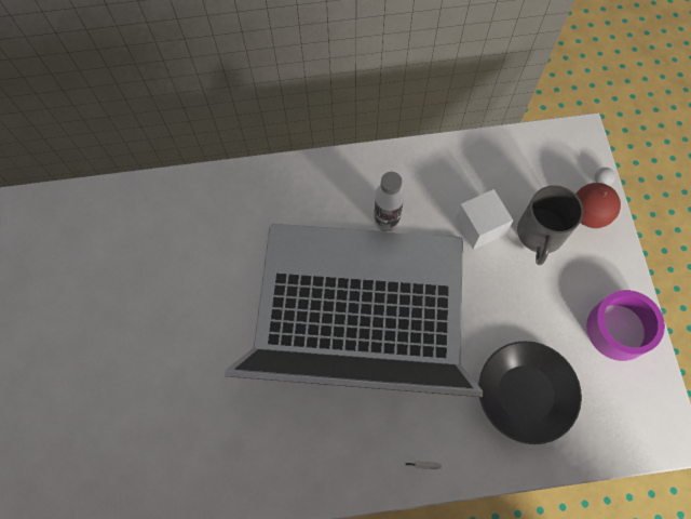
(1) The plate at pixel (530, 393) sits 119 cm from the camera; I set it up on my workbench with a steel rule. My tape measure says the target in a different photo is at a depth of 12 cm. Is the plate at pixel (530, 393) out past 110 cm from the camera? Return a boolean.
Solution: true
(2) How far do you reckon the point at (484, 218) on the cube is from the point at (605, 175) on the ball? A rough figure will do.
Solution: 28 cm
